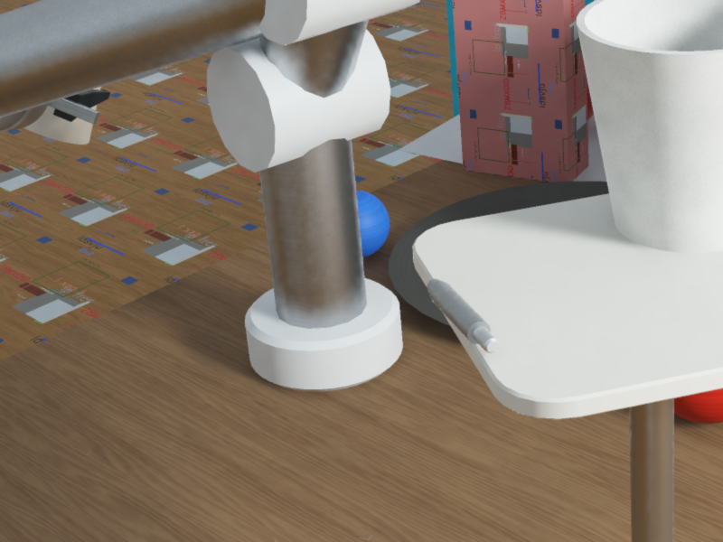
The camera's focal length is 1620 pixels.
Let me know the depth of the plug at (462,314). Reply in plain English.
Relative to the camera, the plug at (462,314) sits at a depth of 55.4cm.
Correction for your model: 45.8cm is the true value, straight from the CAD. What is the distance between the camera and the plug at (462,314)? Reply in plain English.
Seen from the camera, the plug at (462,314) lies at a depth of 45.8cm.
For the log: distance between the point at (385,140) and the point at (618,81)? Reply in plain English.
Between the point at (385,140) and the point at (618,81), the distance is 238.2cm.
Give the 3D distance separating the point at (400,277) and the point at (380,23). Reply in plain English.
Measured point to point, the point at (400,277) and the point at (380,23) are 261cm apart.
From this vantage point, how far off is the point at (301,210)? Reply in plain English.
Measured from the camera, the point at (301,210) is 78.9cm away.
